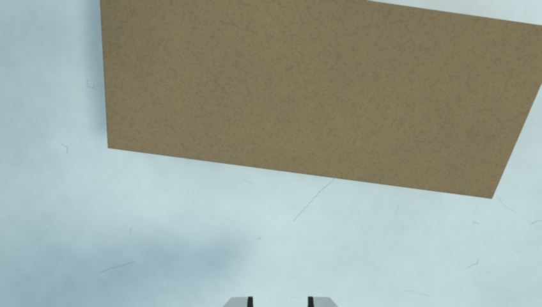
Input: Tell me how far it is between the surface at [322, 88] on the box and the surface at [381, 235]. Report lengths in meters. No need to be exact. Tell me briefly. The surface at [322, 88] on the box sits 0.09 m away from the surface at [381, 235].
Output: No need to estimate: it's 0.09 m.
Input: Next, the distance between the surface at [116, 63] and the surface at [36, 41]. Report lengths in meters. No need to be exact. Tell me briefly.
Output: Straight line: 0.05 m.
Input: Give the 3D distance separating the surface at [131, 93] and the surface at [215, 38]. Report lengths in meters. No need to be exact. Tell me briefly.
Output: 0.03 m
